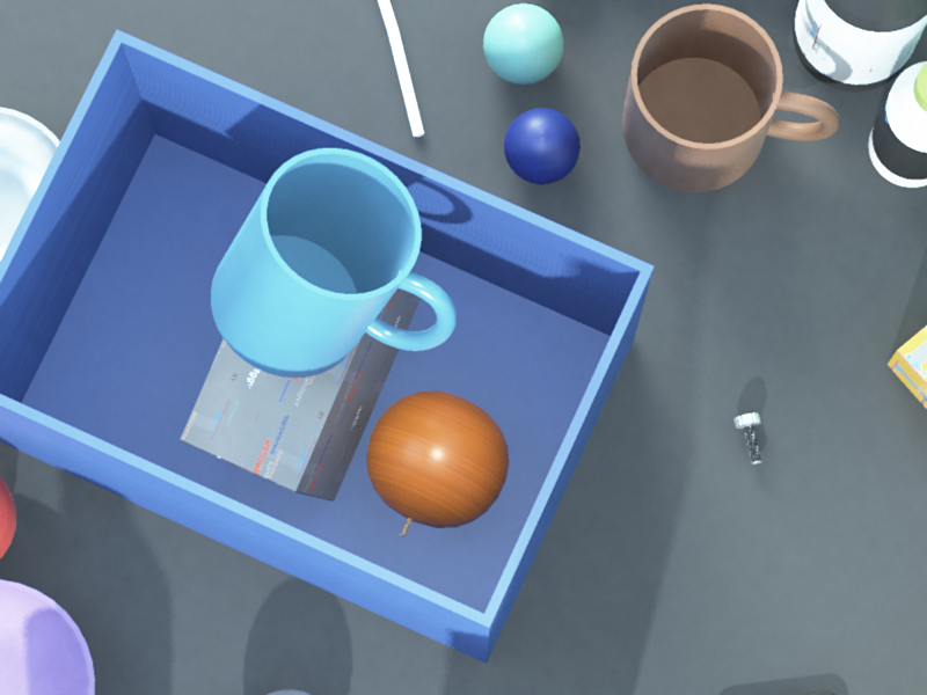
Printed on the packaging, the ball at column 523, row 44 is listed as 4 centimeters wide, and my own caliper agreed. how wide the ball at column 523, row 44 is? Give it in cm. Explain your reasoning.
Physical size ≈ 4.0 cm (from the question)
So the width is 4.0 cm.
